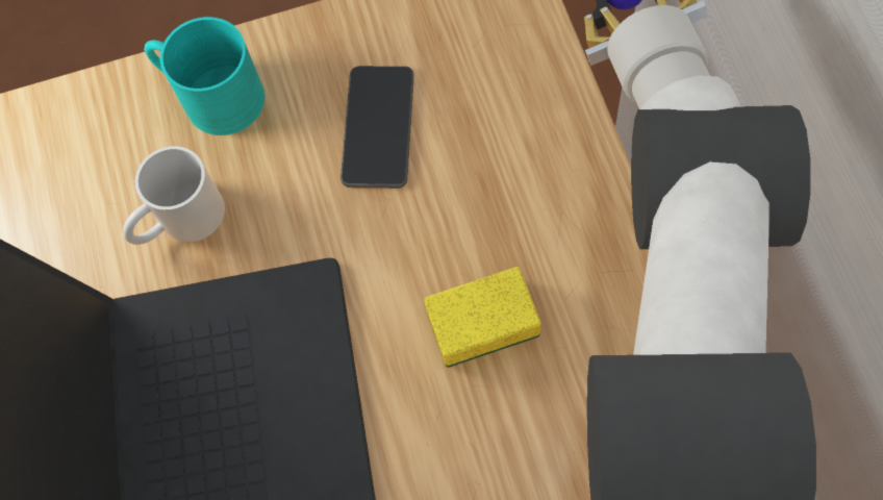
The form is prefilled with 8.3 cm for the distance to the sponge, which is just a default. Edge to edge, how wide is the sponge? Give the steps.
Distance ≈ 105.7 cm
Endpoints: (434, 333), (532, 300)
Size in pixels = sqrt((532 - 434)^2 + (333 - 300)^2) = 103 px
Focal length ≈ 1100 px
Real size = distance * size in pixels / focal length = 105.7 * 103 / 1100 = 9.9 cm
